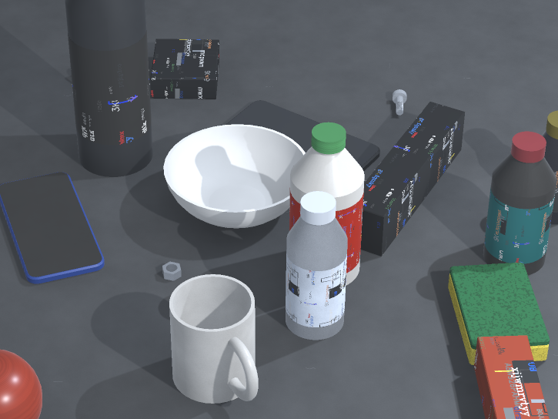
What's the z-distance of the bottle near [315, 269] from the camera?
Somewhere near 1.33 m.
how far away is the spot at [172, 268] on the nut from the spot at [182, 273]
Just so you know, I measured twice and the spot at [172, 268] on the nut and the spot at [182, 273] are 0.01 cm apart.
I think there's been a mix-up: it looks like 0.01 m, not 0.01 cm.
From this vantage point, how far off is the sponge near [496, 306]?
1.38 m or so.
